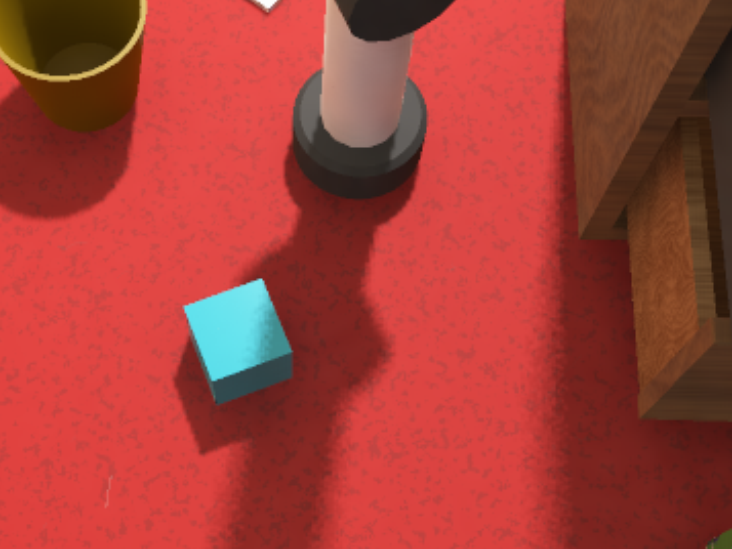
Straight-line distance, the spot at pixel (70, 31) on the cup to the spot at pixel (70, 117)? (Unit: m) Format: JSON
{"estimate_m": 0.061}
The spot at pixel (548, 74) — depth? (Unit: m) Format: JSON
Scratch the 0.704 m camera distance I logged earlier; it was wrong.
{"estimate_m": 0.719}
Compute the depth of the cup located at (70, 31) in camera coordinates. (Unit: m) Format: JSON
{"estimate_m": 0.695}
